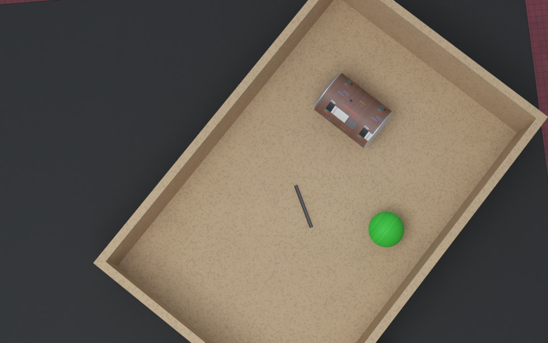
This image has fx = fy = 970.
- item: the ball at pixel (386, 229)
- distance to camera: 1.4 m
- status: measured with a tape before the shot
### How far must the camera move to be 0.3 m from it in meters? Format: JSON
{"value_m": 1.1}

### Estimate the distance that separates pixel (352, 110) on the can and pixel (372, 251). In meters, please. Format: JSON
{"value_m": 0.21}

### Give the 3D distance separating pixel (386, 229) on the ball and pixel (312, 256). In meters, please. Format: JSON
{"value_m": 0.12}

